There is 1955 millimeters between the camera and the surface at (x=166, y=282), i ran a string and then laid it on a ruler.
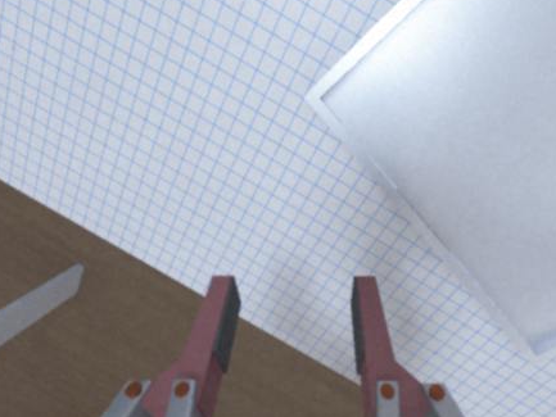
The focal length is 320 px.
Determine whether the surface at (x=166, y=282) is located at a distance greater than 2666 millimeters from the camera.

No.

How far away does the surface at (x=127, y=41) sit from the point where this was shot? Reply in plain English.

274 millimeters from the camera.

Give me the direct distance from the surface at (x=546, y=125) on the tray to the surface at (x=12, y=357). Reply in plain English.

I get 3384 millimeters.

